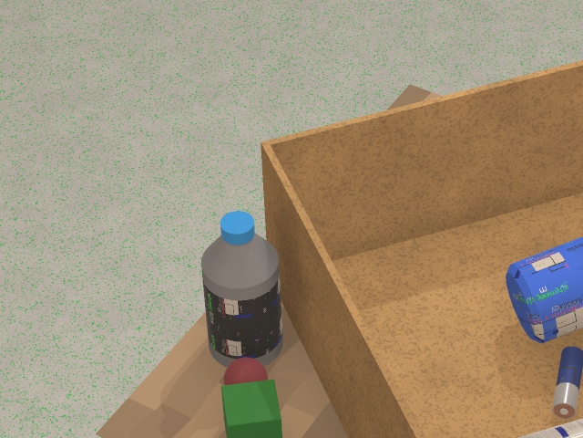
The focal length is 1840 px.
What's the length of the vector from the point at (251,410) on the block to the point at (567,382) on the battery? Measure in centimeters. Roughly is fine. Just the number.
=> 28
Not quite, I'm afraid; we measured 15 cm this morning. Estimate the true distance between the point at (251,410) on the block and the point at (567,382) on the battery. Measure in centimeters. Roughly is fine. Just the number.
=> 15
